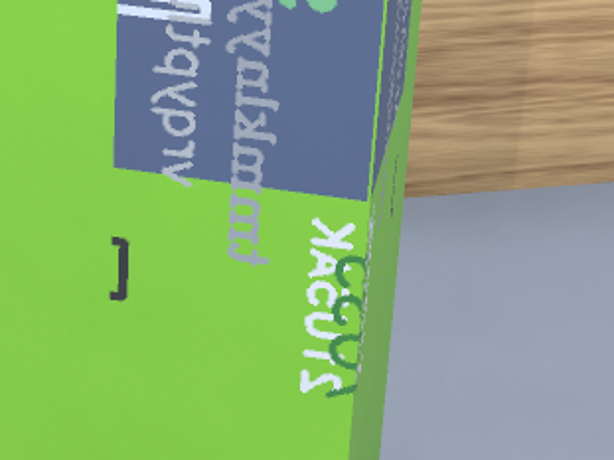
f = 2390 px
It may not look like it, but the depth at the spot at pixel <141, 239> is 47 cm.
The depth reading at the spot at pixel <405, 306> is 67 cm.
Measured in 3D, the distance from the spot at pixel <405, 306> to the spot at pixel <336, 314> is 20 cm.
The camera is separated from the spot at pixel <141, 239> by 47 cm.
